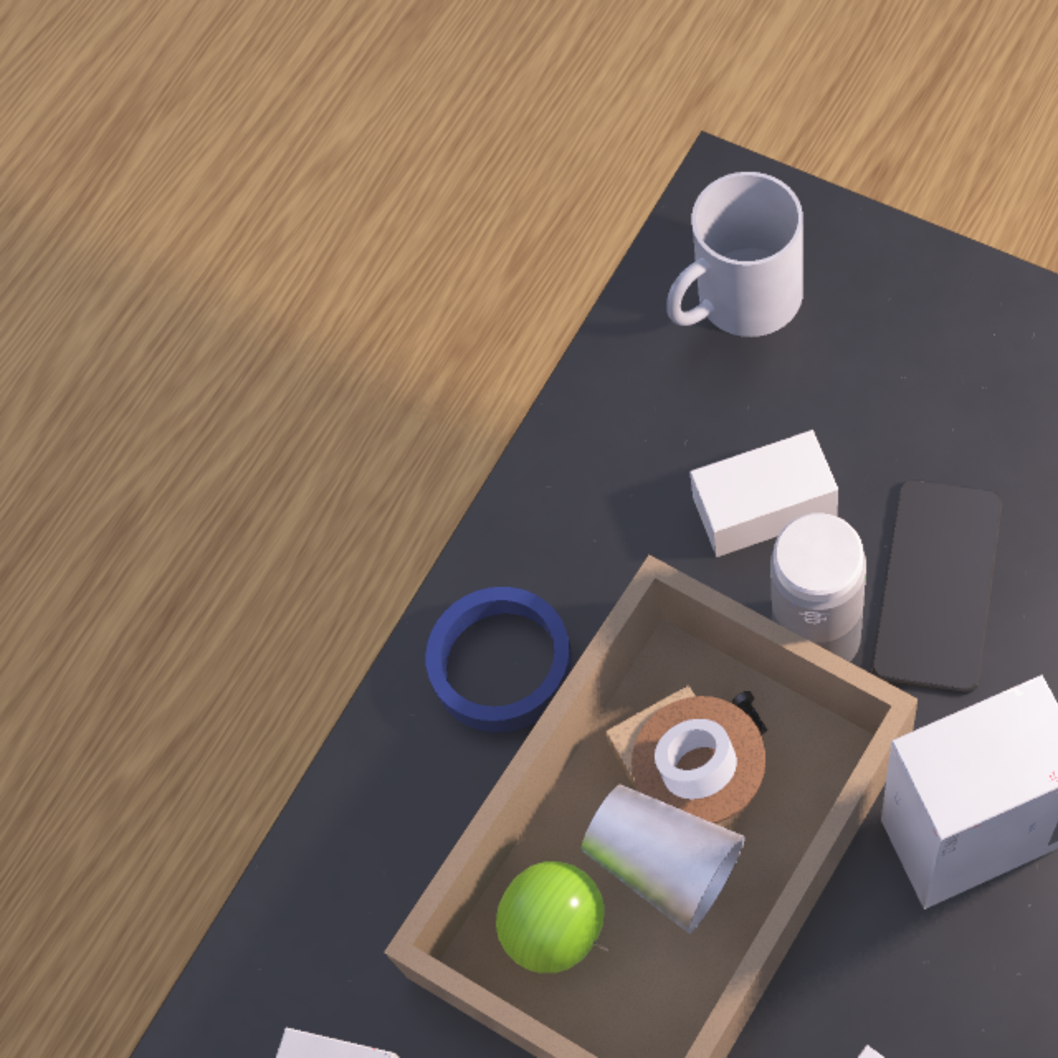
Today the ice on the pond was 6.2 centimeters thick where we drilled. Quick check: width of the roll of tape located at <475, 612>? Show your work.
Depth ≈ 127.5 cm
Edges: (439, 618), (554, 695)
Apparent size = √((554 − 439)² + (695 − 618)²) = 138 px
Focal length ≈ 1910 px
True size = depth × apparent size ÷ focal length = 127.5 × 138 ÷ 1910 = 9.2 cm
